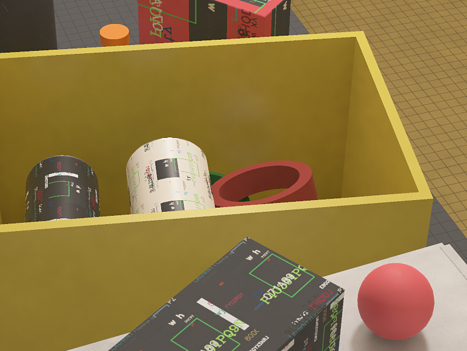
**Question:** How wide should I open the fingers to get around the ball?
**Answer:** approx. 1.7 in

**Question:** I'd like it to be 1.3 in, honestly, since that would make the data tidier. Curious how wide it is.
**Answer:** approx. 1.7 in

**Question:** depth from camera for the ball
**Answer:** approx. 27.8 in

